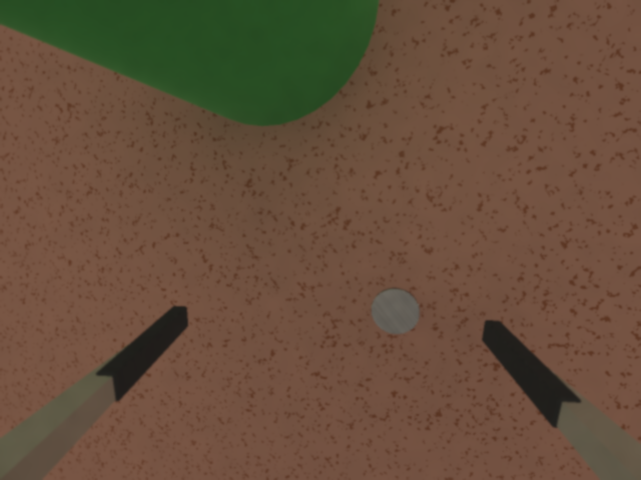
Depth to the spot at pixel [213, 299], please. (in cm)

Roughly 15.7 centimetres from the viewpoint.

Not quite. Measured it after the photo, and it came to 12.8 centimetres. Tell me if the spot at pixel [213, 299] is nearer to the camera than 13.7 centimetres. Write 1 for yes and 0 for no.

1

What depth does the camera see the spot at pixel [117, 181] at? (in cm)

The depth is 13.1 centimetres.

